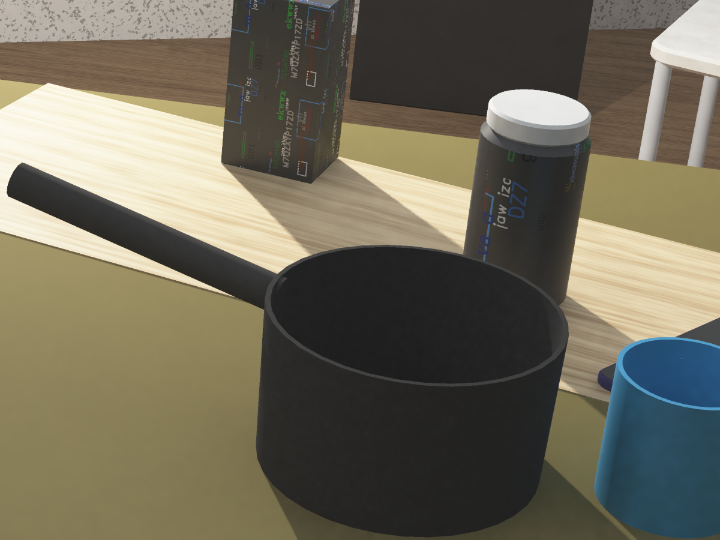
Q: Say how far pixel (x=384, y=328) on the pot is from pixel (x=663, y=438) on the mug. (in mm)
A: 202
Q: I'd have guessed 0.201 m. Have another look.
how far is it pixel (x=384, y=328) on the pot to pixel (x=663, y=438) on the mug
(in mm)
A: 202
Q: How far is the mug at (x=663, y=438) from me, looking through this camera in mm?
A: 1049
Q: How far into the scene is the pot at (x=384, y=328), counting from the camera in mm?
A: 1173
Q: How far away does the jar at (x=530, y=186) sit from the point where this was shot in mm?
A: 1251
